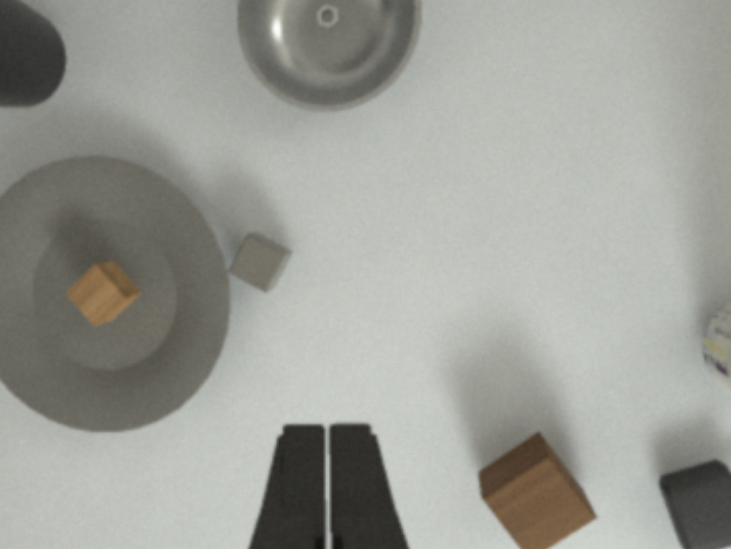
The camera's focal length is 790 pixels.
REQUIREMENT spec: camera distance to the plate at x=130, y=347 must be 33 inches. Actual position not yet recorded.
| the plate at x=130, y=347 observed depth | 16 inches |
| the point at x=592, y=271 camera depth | 15 inches |
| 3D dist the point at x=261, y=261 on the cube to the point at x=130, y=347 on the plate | 4 inches |
